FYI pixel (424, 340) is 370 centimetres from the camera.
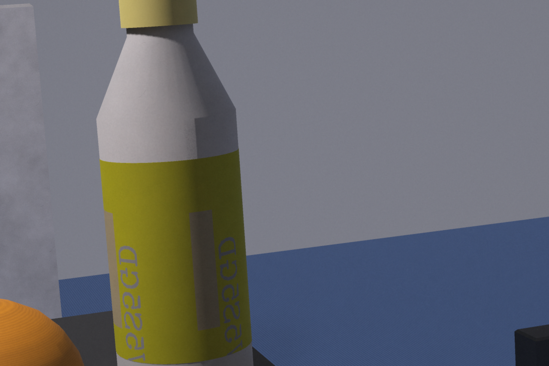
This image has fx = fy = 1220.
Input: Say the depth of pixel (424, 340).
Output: 370 centimetres.
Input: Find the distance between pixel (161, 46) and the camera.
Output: That's 46.2 centimetres.
